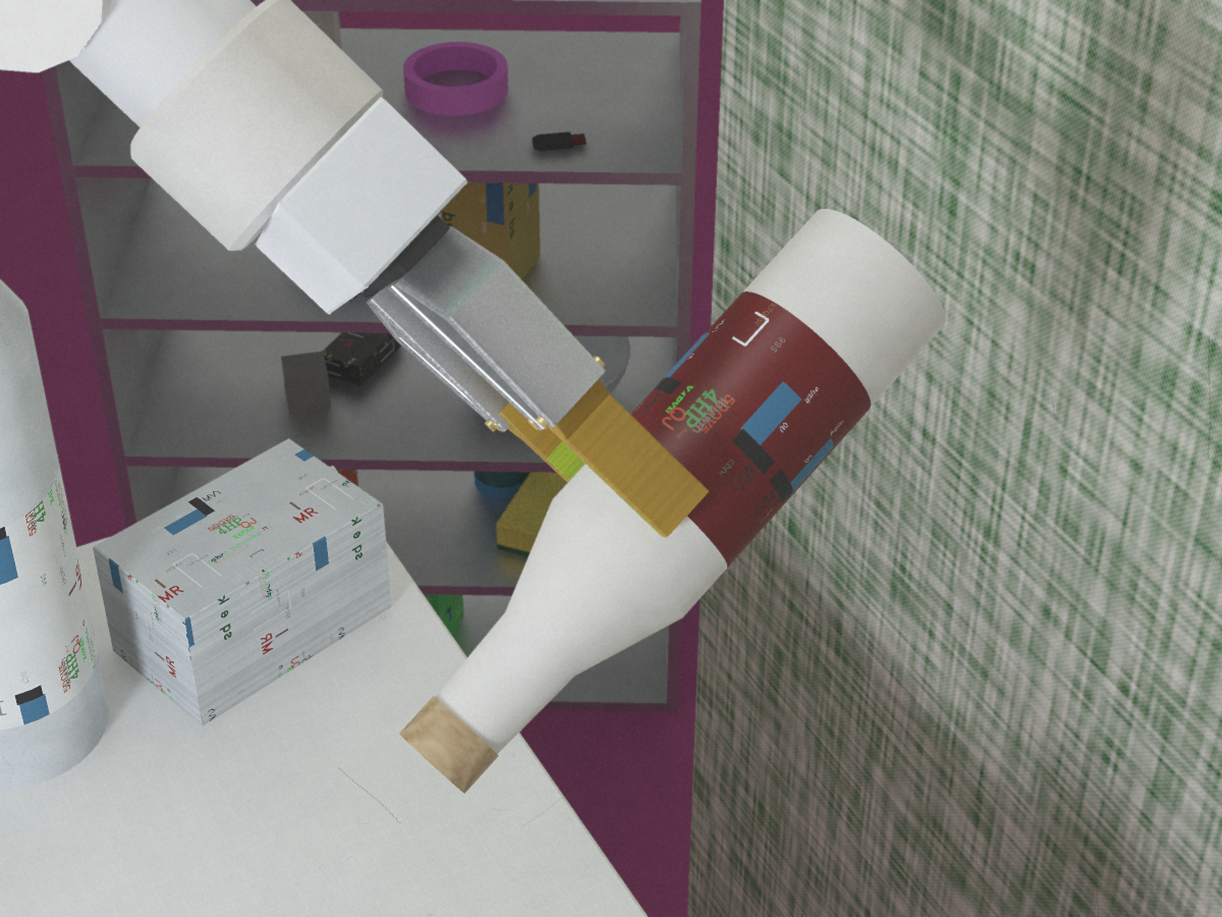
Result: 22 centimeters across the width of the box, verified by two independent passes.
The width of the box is 22 centimeters.
